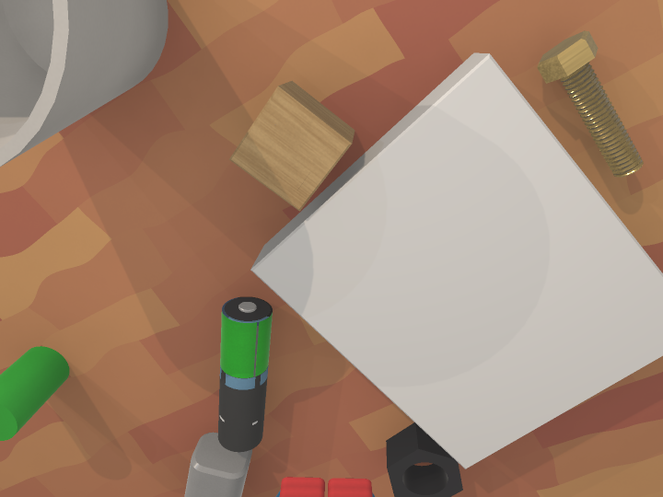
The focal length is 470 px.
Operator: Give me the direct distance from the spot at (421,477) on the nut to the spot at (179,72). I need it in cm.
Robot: It's about 21 cm.
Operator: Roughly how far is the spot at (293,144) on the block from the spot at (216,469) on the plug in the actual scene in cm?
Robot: Around 15.6 cm, point to point.
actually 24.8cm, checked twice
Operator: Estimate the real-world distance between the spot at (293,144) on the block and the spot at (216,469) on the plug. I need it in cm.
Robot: Based on your figure, 24.8 cm.
